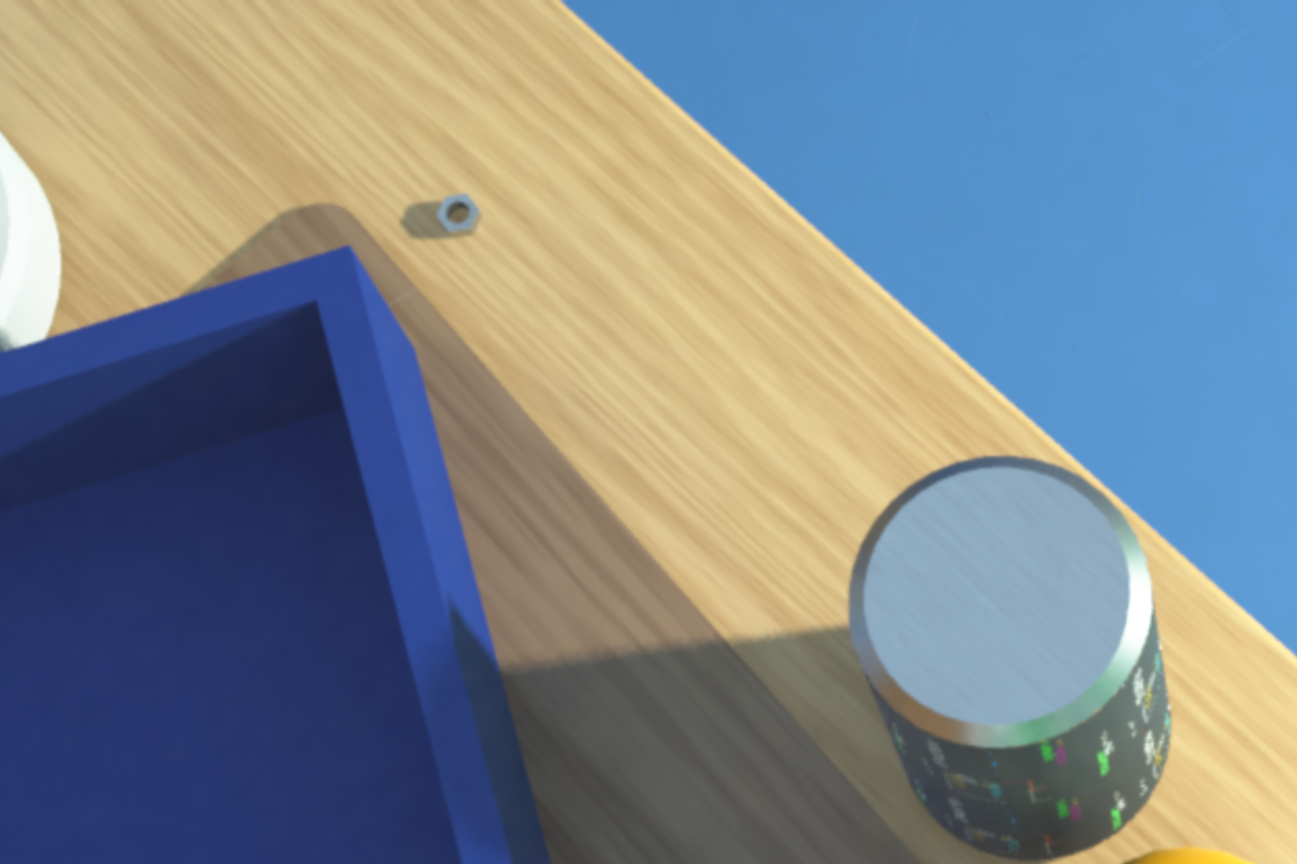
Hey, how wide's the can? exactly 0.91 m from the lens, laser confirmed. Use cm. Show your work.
Distance ≈ 91.0 cm (as stated)
Opposite edges: (872, 687), (1155, 630)
Apparent span = sqrt((1155 - 872)^2 + (687 - 630)^2) = 289 px
Focal length ≈ 4320 px
Actual span = distance * apparent span / focal length = 91.0 * 289 / 4320 = 6.1 cm
